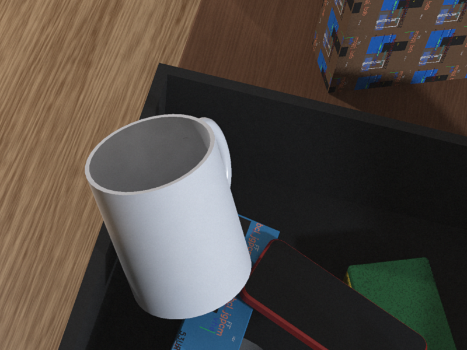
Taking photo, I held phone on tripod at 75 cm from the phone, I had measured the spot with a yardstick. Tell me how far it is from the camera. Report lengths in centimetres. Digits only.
75
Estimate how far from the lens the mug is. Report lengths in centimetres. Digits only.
65.5
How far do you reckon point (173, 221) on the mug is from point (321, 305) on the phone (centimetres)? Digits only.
16.2
